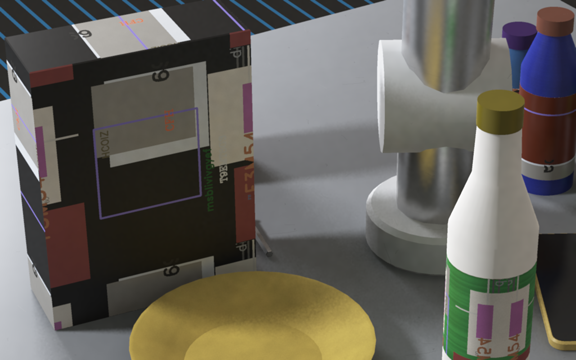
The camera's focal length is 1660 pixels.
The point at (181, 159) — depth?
The camera depth at the point at (181, 159) is 121.5 centimetres.
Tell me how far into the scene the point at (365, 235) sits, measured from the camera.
Along the camera's viewing axis, the point at (365, 235) is 134.2 centimetres out.
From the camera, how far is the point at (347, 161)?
The distance between the lens and the point at (347, 161) is 145.7 centimetres.
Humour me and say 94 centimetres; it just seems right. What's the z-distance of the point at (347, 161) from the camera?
The distance between the lens and the point at (347, 161) is 145.7 centimetres.
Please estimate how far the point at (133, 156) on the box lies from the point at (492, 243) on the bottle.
Going straight from the point at (133, 156) on the box to the point at (492, 243) on the bottle covers 27.9 centimetres.
